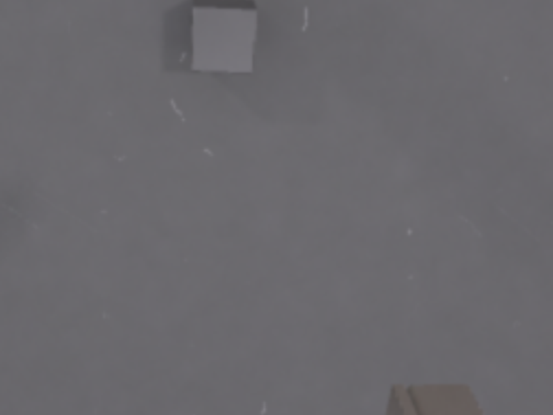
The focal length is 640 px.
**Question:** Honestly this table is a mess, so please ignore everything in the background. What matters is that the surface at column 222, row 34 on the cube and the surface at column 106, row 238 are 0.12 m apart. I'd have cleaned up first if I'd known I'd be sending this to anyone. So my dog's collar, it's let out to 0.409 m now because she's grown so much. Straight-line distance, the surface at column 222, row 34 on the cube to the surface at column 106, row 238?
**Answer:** 0.12 m

